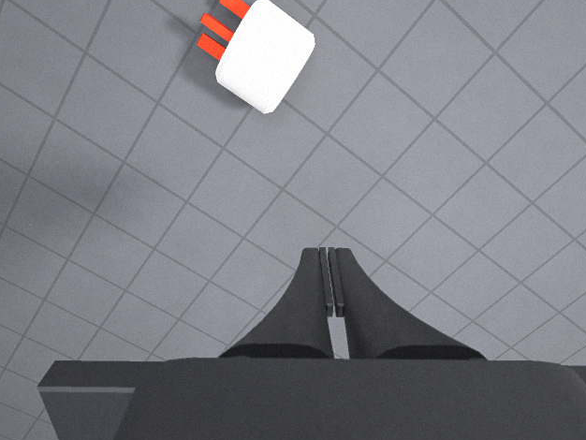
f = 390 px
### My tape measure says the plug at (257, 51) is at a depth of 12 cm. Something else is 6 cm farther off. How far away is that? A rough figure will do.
18 cm

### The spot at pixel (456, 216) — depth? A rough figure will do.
18 cm

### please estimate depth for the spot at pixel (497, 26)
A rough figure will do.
14 cm

